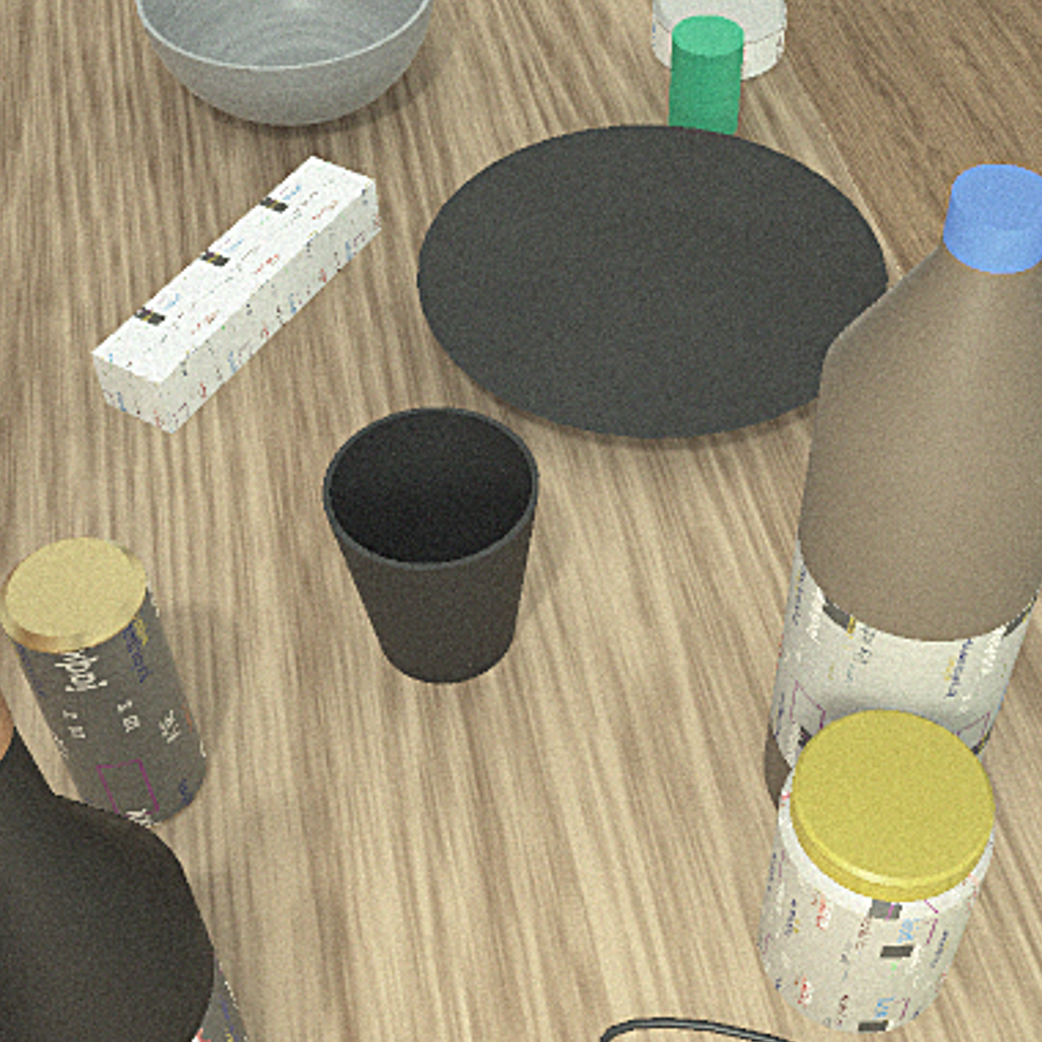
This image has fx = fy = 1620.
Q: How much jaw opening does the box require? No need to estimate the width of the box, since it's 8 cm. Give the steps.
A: Physical size = 8.0 cm (as stated)
There's nothing to calculate: the width is 8.0 cm.
